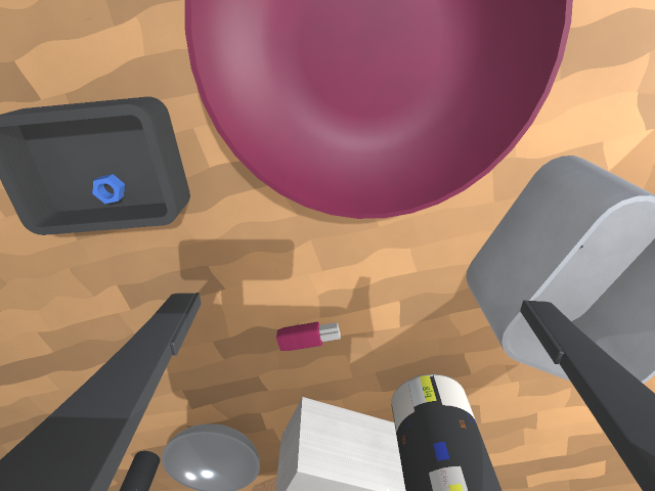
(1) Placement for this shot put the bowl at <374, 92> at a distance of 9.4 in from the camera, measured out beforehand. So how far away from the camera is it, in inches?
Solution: 9.4 in
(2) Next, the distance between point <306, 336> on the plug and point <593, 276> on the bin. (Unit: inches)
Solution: 8.6 in
